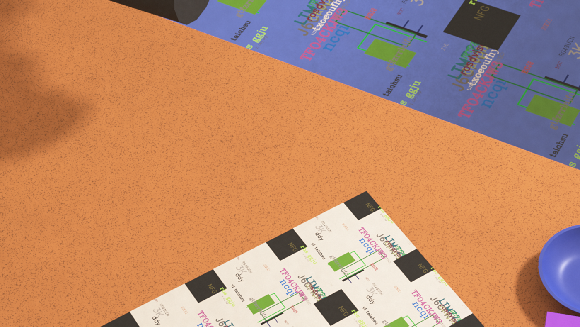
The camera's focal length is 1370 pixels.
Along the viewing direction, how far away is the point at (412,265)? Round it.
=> About 1.21 m.
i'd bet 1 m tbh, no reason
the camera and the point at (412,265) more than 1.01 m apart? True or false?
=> True.
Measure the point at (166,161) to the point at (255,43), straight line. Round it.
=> About 1.21 m.
